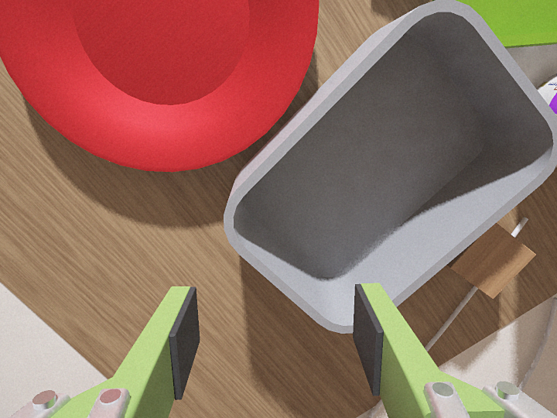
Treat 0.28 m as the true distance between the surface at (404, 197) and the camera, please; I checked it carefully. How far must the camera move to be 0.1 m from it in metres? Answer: That comes to 0.18 m.
